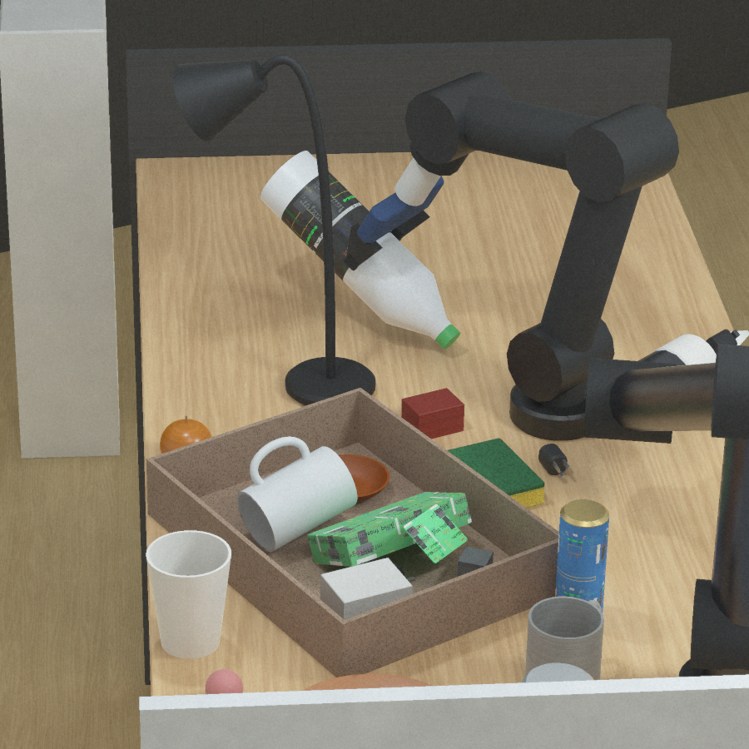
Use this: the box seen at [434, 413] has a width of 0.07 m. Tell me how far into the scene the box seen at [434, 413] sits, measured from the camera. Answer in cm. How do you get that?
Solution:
True size = 7.0 cm (as stated)
Edge pixels: (407, 421), (464, 407)
Size in the image = sqrt((464 - 407)^2 + (421 - 407)^2) = 59 px
Focal length: about 2770 px
Depth = focal length * true size / size in the image = 2770 * 7.0 / 59 = 328.6 cm
